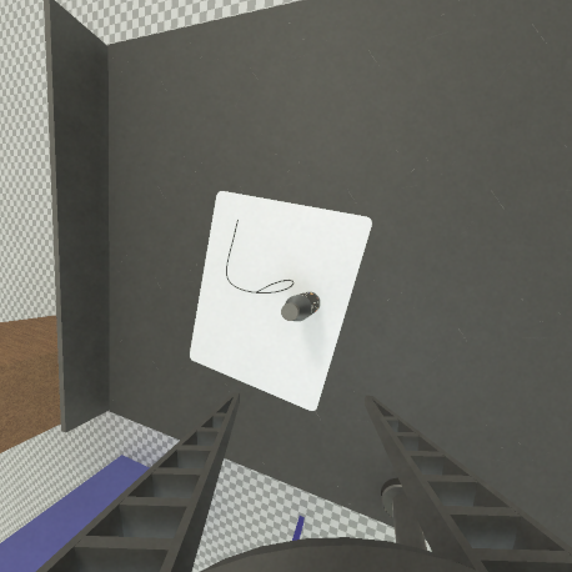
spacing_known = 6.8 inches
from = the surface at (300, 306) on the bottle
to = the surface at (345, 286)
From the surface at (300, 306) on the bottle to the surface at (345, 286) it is 6.8 inches.
